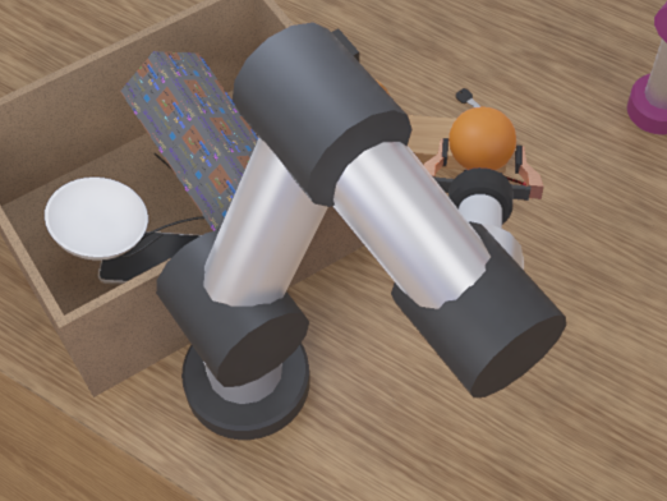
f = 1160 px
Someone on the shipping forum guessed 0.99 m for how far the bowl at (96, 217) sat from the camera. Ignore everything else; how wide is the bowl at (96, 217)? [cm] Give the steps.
Distance from the camera: about 130.8 cm
Endpoints: (46, 218), (146, 218)
Size in the image = 146 - 46 = 100 px
Actual size = distance from the camera * size in the image / focal length = 130.8 * 100 / 1160 = 11.3 cm
